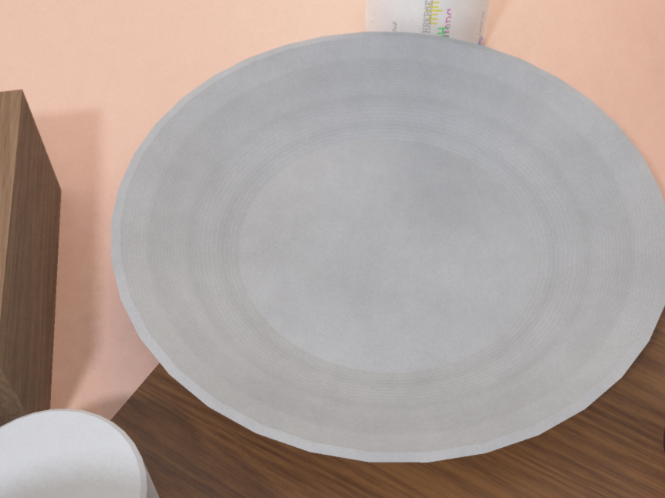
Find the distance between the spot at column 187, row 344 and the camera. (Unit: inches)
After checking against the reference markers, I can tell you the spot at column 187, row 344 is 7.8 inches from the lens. It's 7.8 inches away.
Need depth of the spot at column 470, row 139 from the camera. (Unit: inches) Depth: 9.9 inches.
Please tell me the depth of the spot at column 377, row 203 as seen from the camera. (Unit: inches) 9.4 inches.
